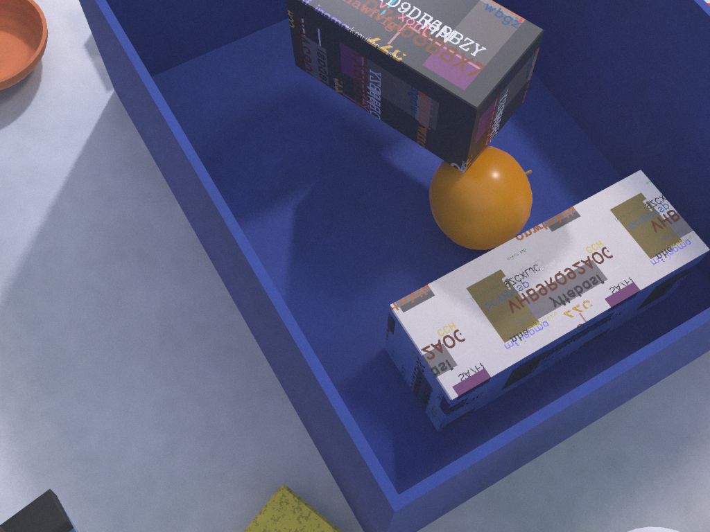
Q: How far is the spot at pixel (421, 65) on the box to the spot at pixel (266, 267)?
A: 18.4cm
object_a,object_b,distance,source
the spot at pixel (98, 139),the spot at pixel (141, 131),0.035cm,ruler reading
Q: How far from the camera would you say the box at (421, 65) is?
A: 47.4cm
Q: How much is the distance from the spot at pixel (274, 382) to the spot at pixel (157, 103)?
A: 20.3cm
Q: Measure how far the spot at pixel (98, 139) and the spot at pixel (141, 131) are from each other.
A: It looks closer to 4.8cm, so I'd double-check that 0.035cm.
